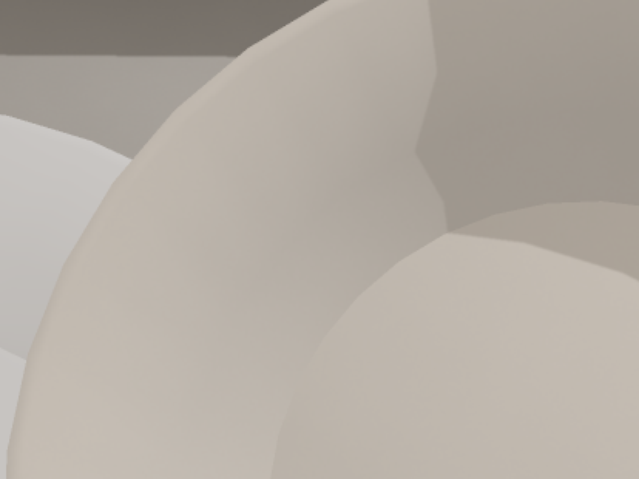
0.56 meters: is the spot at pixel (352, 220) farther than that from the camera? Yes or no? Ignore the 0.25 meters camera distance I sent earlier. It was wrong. No.
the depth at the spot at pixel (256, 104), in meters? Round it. About 0.39 meters from the camera.
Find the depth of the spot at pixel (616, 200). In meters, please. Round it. About 0.4 meters.
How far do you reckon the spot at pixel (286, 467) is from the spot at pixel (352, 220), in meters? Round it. My estimate is 0.04 meters.
